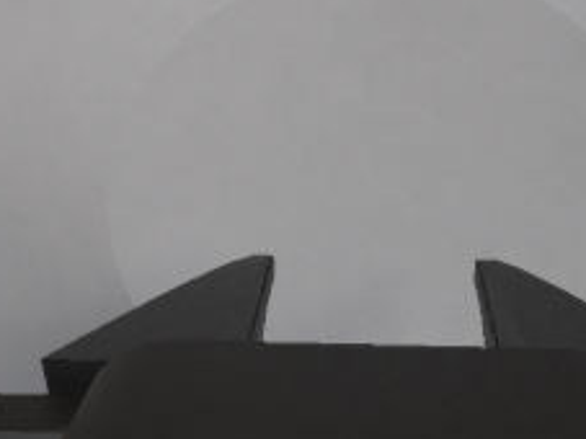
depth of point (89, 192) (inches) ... 6.4
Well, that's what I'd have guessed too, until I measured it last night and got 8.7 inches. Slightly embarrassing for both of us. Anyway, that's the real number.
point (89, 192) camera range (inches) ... 8.7
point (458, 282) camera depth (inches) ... 8.9
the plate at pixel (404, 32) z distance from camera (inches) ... 7.2
